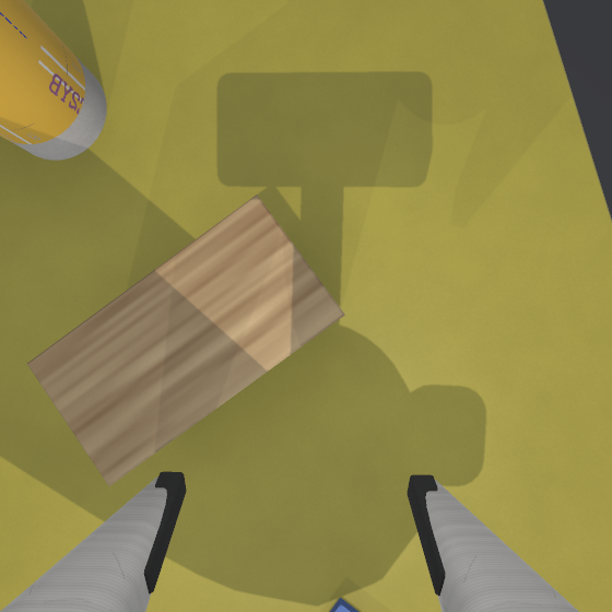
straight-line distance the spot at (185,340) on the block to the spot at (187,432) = 63 millimetres
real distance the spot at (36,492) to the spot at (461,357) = 184 millimetres
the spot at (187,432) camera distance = 158 millimetres
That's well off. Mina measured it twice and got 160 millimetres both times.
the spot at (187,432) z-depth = 160 millimetres
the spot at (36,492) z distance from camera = 162 millimetres
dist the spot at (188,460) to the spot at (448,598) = 109 millimetres
